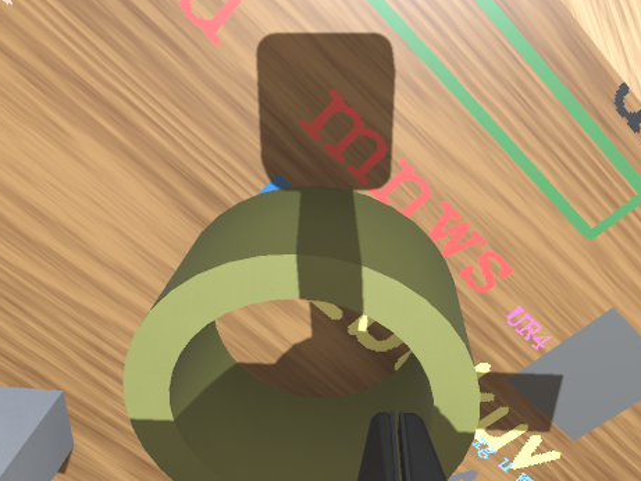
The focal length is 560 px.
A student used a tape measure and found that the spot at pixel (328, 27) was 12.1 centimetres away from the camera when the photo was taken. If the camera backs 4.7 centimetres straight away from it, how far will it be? 16.8 centimetres.
